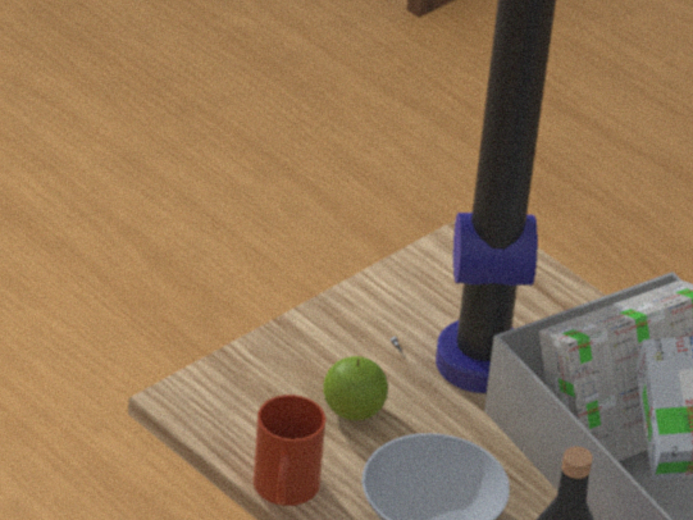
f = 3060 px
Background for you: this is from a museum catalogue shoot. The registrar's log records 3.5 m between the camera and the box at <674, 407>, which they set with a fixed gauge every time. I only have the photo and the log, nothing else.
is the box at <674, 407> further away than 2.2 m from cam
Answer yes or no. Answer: yes
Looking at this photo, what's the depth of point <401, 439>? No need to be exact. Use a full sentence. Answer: The distance from the camera to point <401, 439> is 3.6 m.
